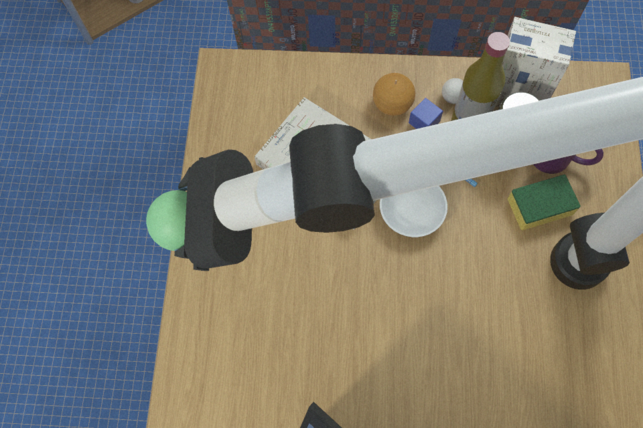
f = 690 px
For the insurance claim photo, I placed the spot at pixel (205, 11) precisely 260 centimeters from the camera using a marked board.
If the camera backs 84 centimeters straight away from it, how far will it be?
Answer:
344 centimeters
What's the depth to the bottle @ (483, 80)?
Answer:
approx. 120.8 centimeters
